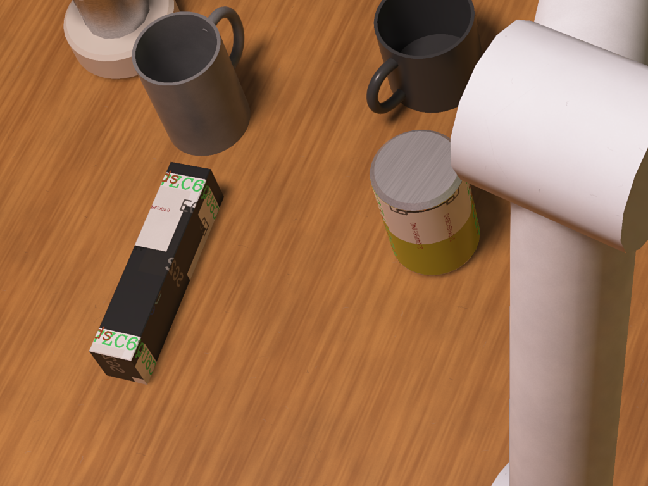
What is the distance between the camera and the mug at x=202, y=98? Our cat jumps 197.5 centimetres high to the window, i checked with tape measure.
133 centimetres

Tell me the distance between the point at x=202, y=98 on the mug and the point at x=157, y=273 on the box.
15.6 centimetres

